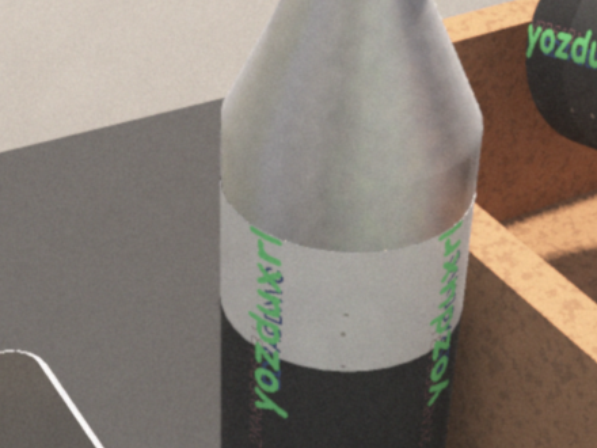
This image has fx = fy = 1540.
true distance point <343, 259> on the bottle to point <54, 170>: 22 centimeters
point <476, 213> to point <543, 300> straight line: 4 centimeters
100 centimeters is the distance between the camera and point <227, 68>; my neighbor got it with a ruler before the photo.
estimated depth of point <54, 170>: 51 centimeters
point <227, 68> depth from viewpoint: 100 centimeters
